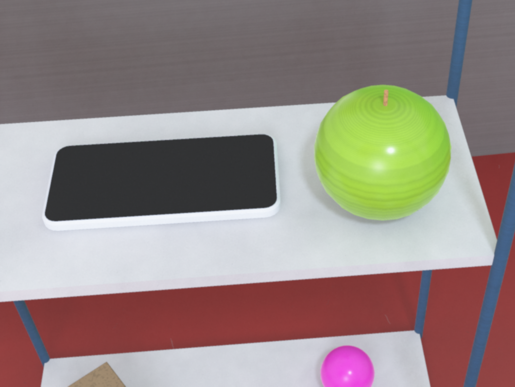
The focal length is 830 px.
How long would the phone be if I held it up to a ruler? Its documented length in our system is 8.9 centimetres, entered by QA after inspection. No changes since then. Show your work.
Physical span = 8.9 cm (your figure)
There's nothing to calculate: the length is 8.9 cm.
